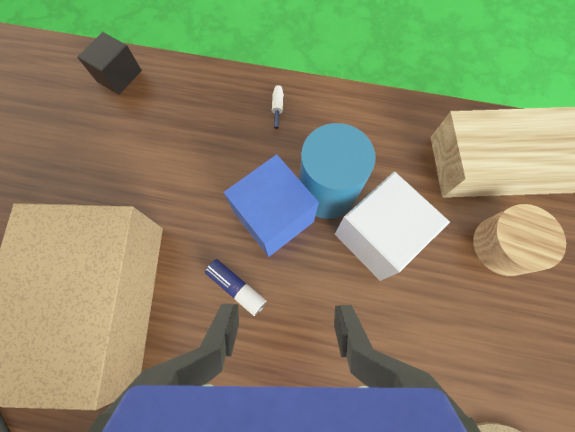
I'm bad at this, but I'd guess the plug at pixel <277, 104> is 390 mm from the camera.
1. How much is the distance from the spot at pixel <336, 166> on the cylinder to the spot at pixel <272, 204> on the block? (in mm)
Looks like 50 mm.
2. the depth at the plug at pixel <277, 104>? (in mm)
Its depth is about 295 mm.
